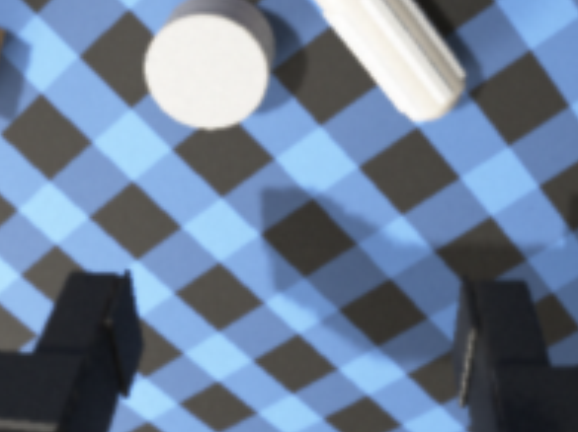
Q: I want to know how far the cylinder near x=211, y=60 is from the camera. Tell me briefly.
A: Looks like 0.207 m.
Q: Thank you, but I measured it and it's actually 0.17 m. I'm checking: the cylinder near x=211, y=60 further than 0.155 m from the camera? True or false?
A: true
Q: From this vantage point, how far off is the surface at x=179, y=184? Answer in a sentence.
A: That's 0.209 m.
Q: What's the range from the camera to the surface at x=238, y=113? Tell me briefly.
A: 0.177 m.
